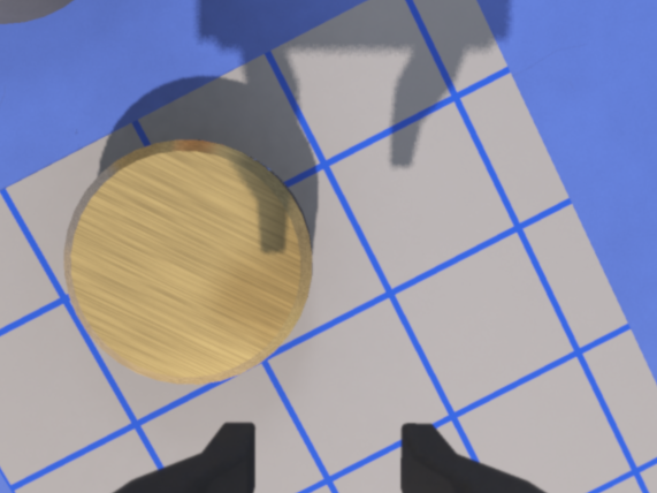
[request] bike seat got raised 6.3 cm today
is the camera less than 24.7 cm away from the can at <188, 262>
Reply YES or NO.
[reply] YES
